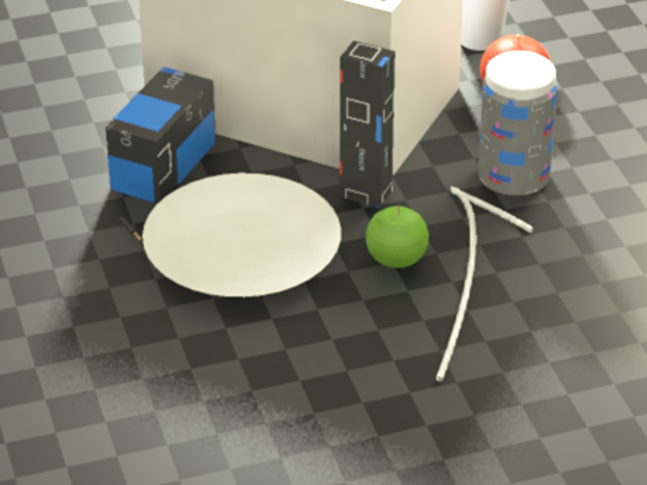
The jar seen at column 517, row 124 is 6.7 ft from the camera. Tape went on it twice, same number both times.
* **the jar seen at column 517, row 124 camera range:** 6.7 ft
